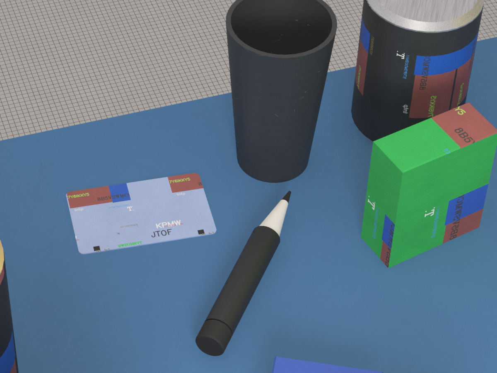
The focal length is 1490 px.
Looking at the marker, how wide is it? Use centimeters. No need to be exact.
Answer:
2
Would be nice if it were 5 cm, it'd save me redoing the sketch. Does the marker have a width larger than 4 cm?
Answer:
No
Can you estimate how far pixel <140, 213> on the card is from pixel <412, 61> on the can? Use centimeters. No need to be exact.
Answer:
19
